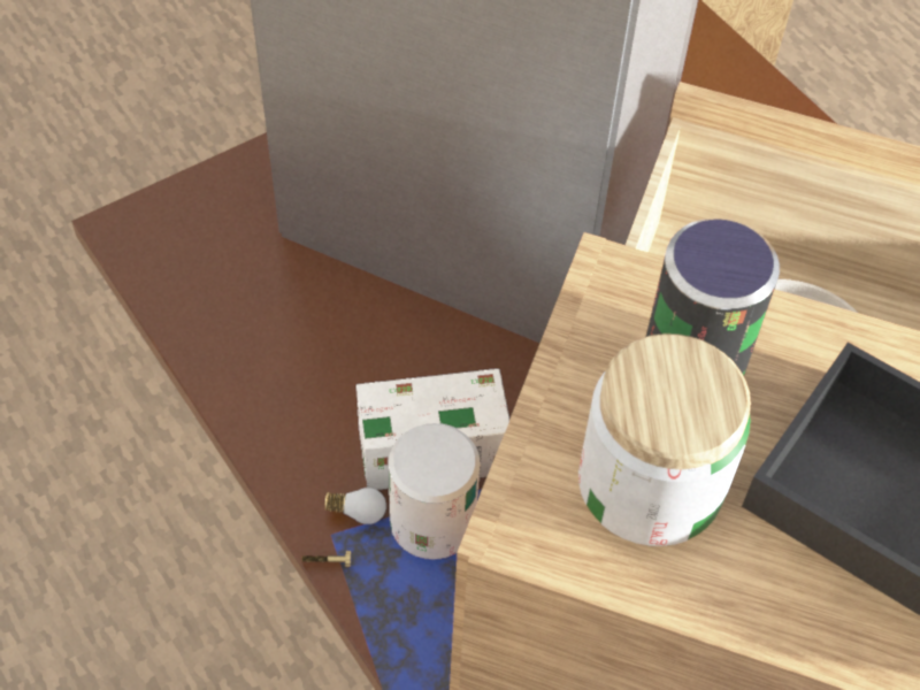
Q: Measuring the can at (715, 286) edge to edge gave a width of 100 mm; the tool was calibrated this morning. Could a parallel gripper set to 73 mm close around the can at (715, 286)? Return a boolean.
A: false
